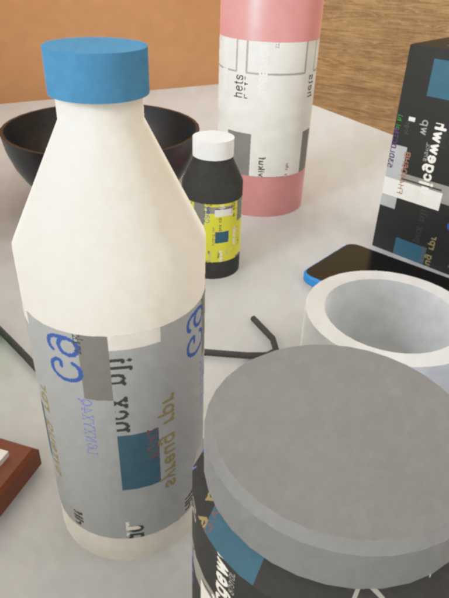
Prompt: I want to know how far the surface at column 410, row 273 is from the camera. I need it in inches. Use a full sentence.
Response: Measured from the camera, the surface at column 410, row 273 is 17 inches away.

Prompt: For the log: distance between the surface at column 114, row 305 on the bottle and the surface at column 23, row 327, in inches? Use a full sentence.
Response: The distance from the surface at column 114, row 305 on the bottle to the surface at column 23, row 327 is 9 inches.

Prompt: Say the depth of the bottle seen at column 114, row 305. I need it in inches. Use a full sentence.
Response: Relative to the camera, the bottle seen at column 114, row 305 sits at a depth of 7 inches.

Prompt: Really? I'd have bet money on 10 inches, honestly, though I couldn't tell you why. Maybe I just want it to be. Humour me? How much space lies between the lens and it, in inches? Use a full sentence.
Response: The scene depth at the bottle seen at column 114, row 305 is 7 inches.

